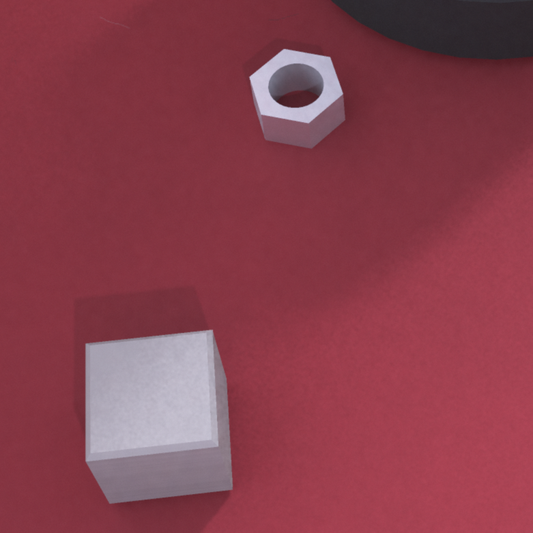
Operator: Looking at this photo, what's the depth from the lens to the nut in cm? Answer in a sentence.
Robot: The distance from the camera to the nut is 42.8 centimeters.
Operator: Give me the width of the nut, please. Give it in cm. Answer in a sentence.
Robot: Edge to edge, the nut spans 2.6 centimeters.
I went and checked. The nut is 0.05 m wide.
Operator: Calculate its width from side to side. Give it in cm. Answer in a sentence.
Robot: The nut has a width of 5 centimeters.
